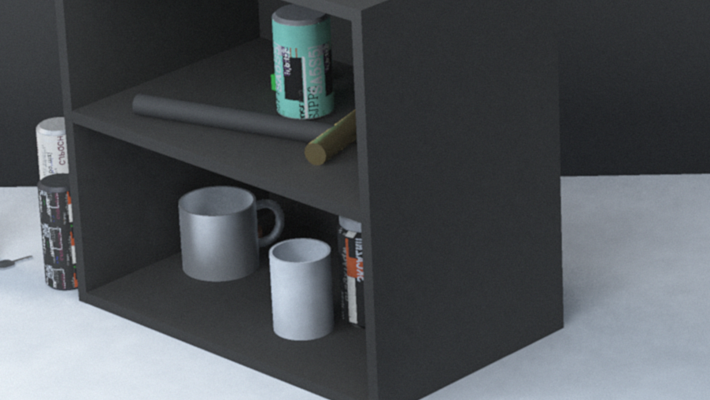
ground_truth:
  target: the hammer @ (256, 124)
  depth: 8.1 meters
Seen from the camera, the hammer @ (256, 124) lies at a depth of 8.1 meters.
